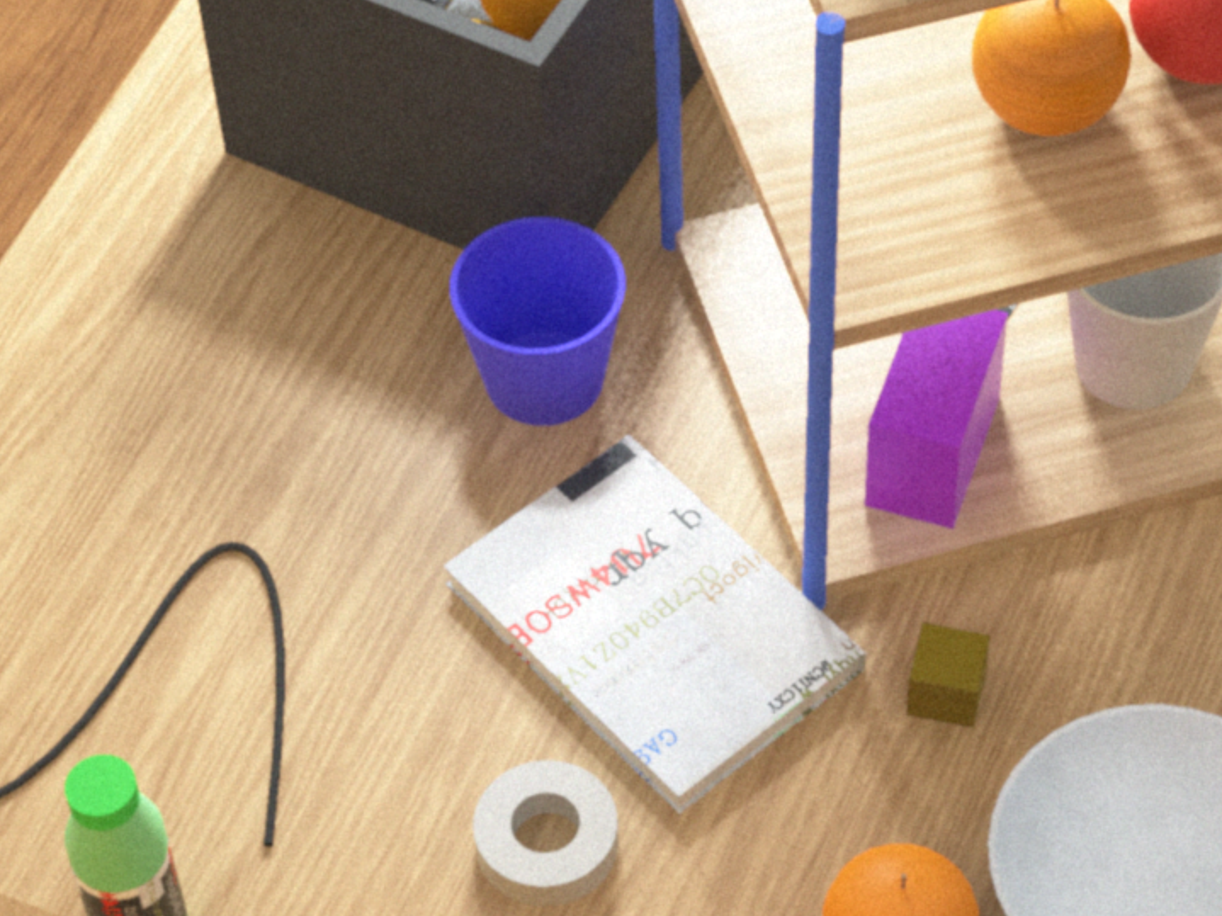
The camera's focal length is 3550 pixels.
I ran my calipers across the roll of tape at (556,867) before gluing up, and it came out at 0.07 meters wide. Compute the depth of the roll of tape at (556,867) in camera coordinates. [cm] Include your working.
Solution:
Physical size = 7.0 cm (as stated)
Edge pixels: (475, 833), (617, 833)
Size in the image = 617 − 475 = 142 px
Distance = focal length × physical size ÷ size in the image = 3550 × 7.0 ÷ 142 = 175.0 cm
